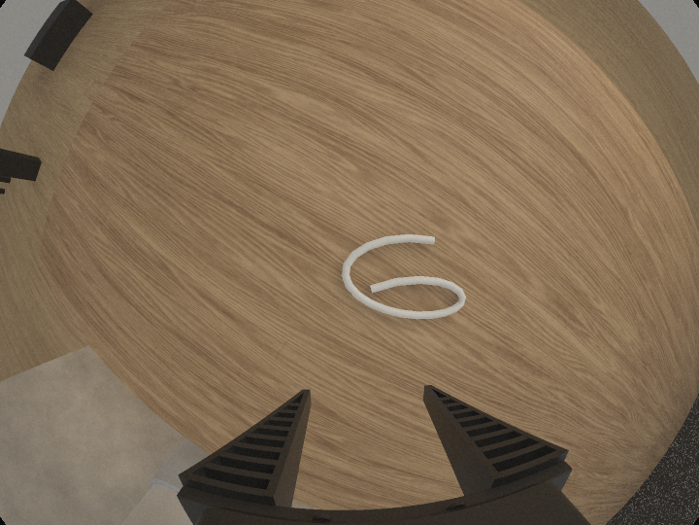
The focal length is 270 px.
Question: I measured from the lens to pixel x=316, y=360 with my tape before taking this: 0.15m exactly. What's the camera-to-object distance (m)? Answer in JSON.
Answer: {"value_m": 0.15}

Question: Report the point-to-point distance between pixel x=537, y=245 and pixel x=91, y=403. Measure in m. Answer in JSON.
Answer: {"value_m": 0.54}

